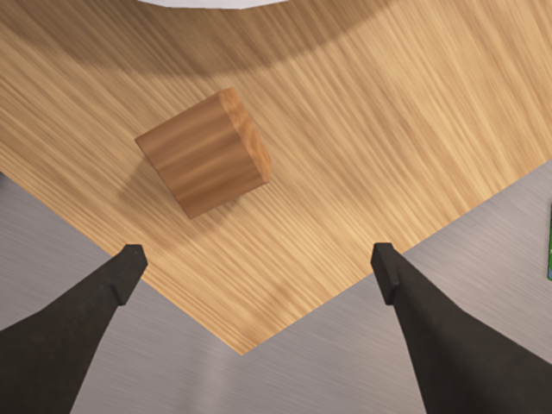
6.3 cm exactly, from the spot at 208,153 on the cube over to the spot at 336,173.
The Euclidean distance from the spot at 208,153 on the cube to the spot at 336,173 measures 6.3 cm.
